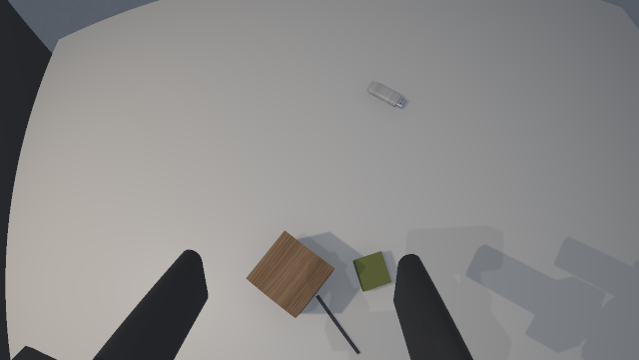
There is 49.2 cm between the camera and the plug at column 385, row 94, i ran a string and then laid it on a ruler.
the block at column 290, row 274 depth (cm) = 33.9
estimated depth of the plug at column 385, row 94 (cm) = 49.2
